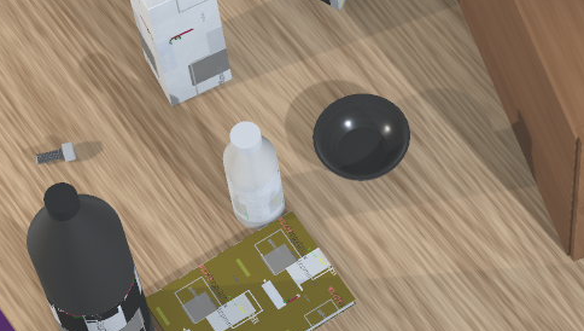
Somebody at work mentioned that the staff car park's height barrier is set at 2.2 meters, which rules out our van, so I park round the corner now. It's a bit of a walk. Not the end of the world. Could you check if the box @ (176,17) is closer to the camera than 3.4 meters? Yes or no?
Yes.
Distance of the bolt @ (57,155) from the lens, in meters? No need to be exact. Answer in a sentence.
The distance from the camera to the bolt @ (57,155) is 2.4 meters.
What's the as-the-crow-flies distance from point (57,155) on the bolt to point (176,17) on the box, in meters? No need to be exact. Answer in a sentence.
The direct distance between point (57,155) on the bolt and point (176,17) on the box works out to 0.2 meters.
